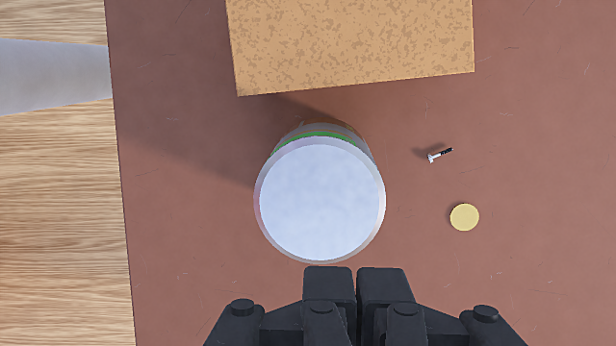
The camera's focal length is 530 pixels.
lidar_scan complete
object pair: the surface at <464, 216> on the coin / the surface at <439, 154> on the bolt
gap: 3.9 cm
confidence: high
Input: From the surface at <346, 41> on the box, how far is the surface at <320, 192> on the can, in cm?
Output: 6.6 cm.
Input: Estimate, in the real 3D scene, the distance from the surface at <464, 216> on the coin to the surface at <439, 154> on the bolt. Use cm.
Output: 3.9 cm.
